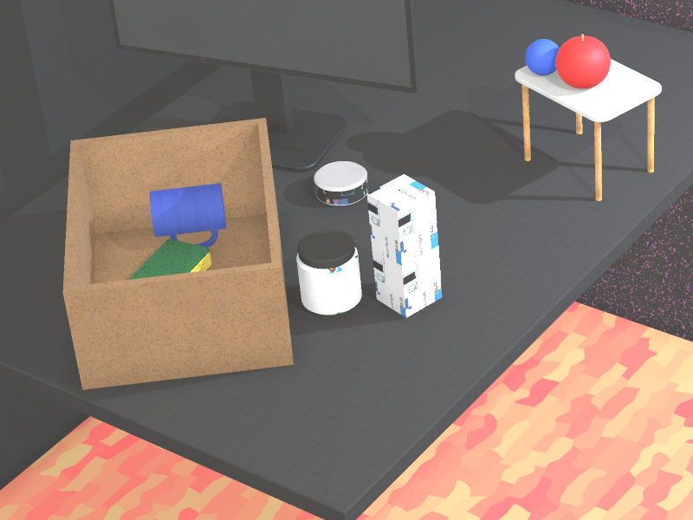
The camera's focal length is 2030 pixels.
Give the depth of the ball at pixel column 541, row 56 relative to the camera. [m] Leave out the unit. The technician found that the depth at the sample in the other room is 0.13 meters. 3.12
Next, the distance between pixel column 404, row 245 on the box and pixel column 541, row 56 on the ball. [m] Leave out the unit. 0.44
